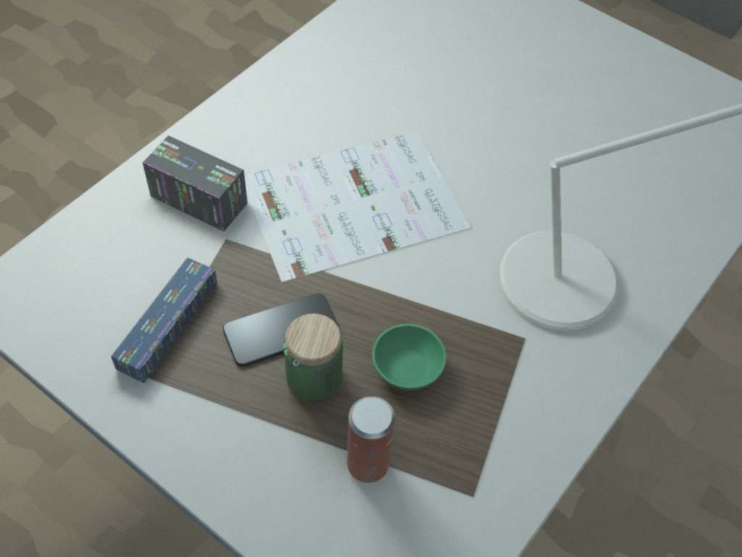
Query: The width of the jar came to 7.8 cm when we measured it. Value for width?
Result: 7.8 cm.
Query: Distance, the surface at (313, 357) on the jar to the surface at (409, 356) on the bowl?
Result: 19.1 cm.
